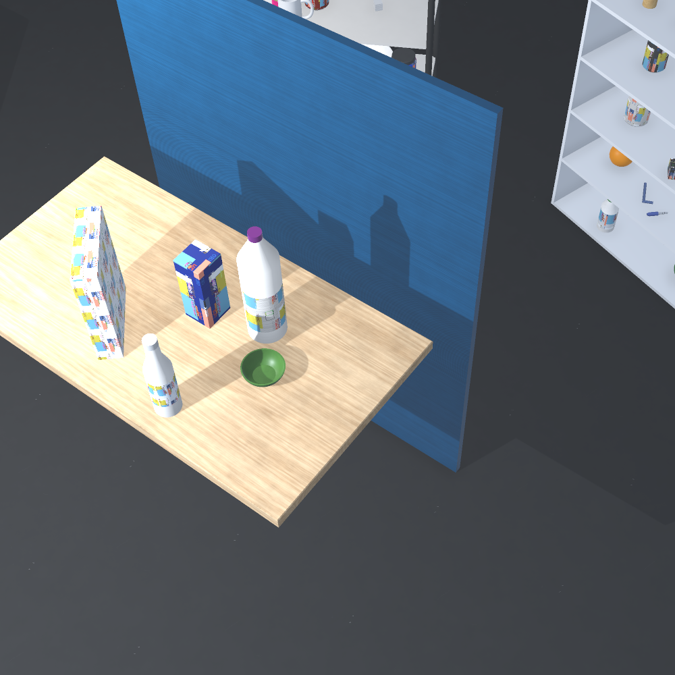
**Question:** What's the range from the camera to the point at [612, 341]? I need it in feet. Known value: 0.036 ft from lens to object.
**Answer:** I think there's been a mix-up: it looks like 10.7 ft, not 0.036 ft.

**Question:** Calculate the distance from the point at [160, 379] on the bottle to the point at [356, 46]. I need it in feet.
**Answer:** 2.5 ft

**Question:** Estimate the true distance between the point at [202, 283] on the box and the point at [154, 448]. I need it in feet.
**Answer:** 3.3 ft

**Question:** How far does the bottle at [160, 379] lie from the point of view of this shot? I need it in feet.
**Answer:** 6.9 ft

